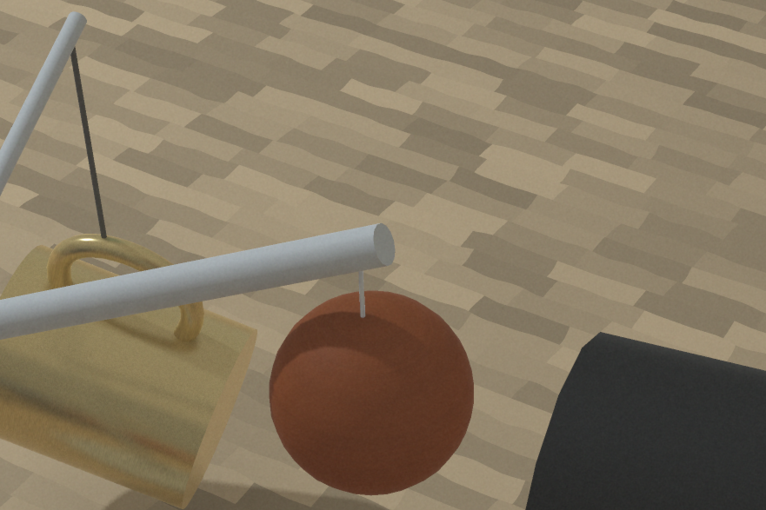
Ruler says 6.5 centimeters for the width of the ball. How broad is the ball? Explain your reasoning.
Real size ~ 6.5 cm (as stated)
No estimate is needed, so the answer is 6.5 cm.
